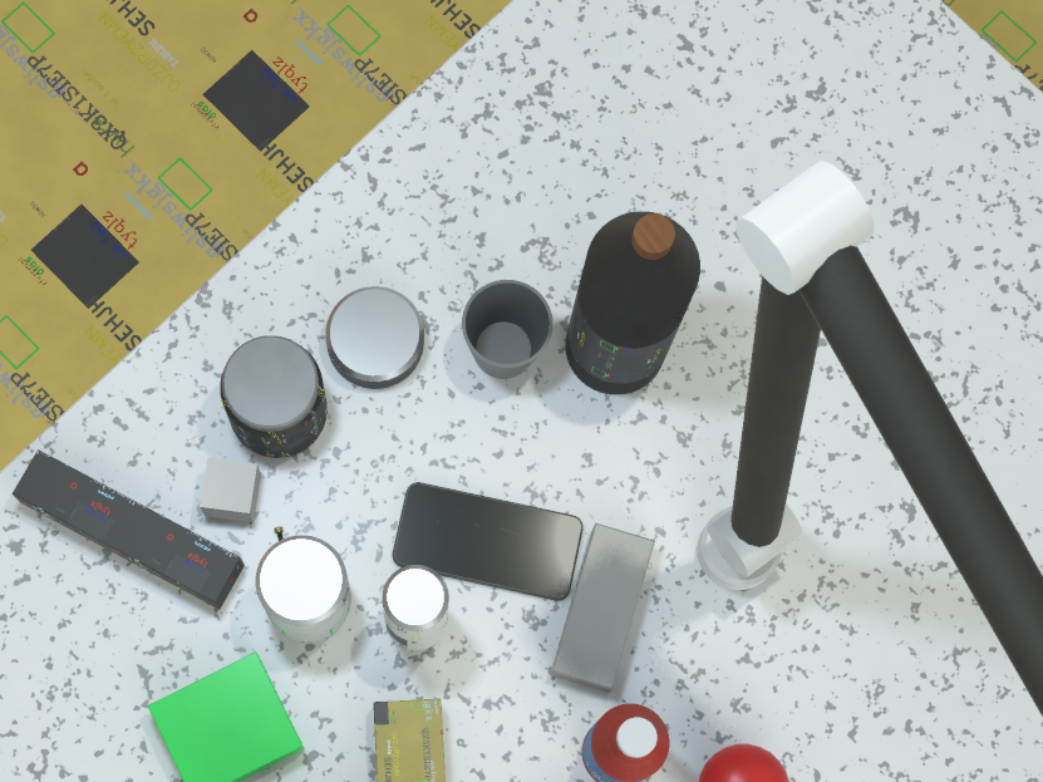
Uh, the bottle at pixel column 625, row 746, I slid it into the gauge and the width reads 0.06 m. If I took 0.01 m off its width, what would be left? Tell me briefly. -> That would be 0.05 m.
